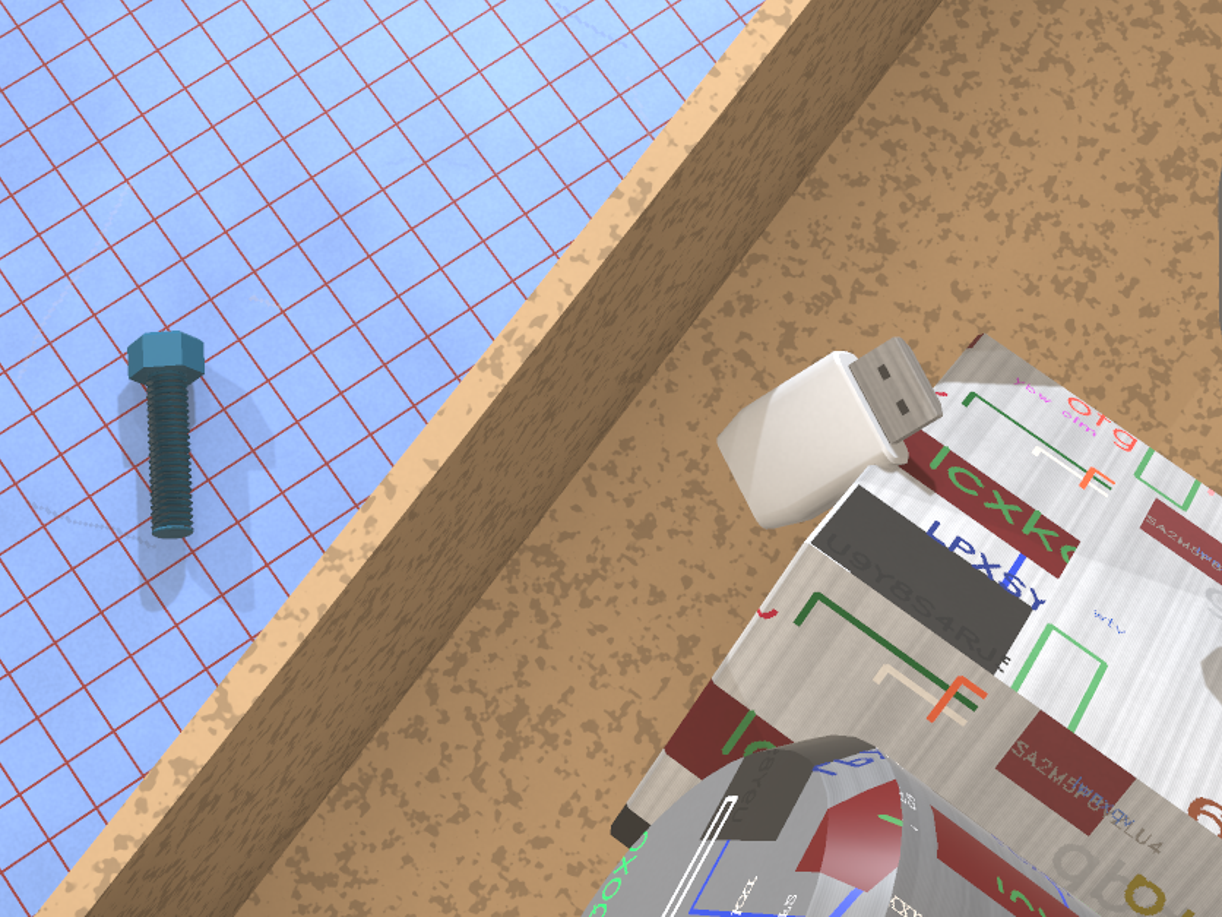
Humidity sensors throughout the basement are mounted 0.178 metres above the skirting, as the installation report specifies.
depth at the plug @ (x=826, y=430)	0.389 metres.
